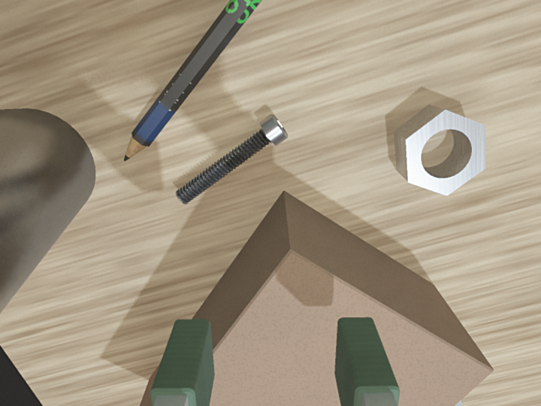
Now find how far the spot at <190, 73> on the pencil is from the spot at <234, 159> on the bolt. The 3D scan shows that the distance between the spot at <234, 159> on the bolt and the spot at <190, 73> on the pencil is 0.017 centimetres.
I think there's been a mix-up: it looks like 3.9 centimetres, not 0.017 centimetres.
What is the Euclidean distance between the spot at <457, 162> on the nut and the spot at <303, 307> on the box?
9.5 centimetres.
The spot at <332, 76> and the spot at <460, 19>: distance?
5.5 centimetres.
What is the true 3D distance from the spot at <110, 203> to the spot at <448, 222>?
16.5 centimetres.
